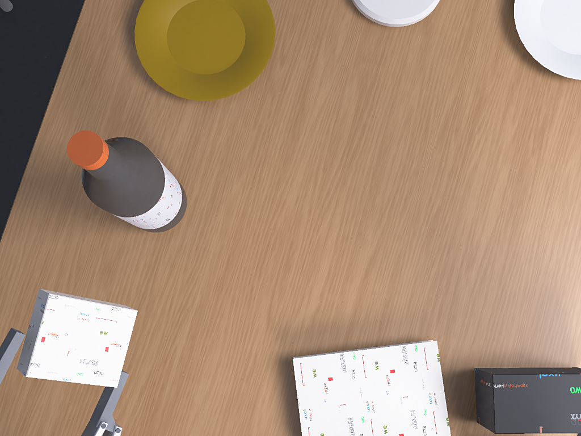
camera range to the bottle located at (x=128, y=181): 641 mm
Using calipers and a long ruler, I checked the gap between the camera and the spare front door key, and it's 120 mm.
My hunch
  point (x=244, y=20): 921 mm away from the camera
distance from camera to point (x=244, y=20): 888 mm
